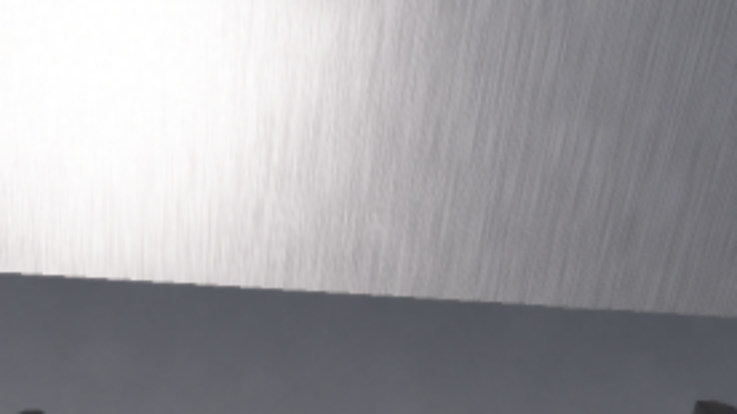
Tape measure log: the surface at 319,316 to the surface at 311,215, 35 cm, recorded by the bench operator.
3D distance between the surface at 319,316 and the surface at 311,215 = 35 cm.
